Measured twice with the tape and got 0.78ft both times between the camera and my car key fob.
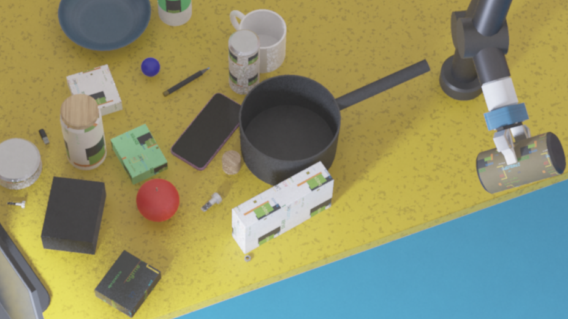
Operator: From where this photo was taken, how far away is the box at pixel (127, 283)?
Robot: Approx. 8.7ft
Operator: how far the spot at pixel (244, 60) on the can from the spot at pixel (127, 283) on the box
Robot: Approx. 1.4ft
